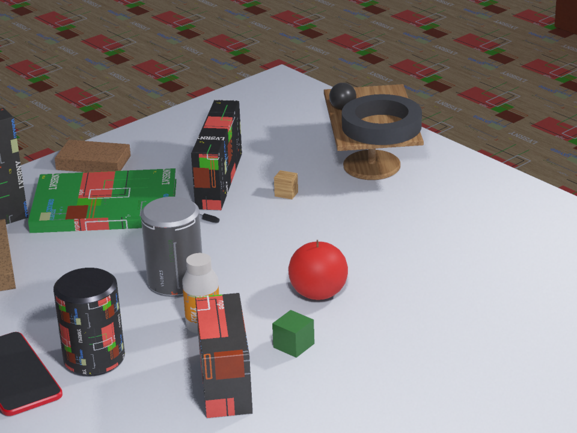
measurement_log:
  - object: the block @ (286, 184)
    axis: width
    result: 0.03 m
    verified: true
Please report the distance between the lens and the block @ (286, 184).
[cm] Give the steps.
True size = 3.0 cm (from the question)
Endpoints: (274, 184), (297, 184)
Size in pixels = 297 - 274 = 23 px
Focal length ≈ 1420 px
Depth = focal length × true size / size in pixels = 1420 × 3.0 / 23 = 185.2 cm
